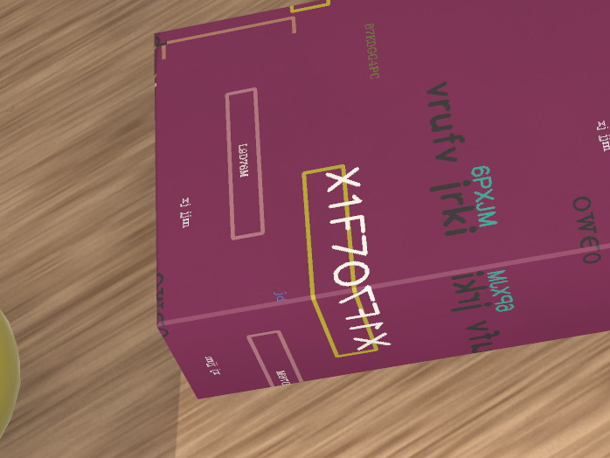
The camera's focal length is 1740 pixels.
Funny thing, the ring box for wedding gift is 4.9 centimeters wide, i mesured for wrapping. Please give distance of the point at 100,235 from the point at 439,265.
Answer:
about 12 centimeters
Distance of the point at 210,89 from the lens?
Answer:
about 46.7 centimeters
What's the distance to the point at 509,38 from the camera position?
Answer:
about 45.4 centimeters
